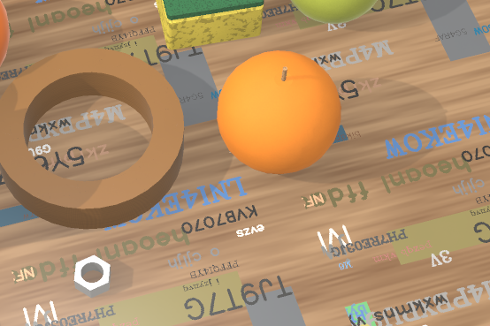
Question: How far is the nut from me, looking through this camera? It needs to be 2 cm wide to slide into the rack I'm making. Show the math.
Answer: True size ≈ 2.0 cm
Edge pixels: (74, 276), (110, 276)
Size in the image = 110 − 74 = 36 px
Focal length ≈ 1180 px
Distance from the camera = focal length × true size / size in the image = 1180 × 2.0 / 36 = 65.6 cm
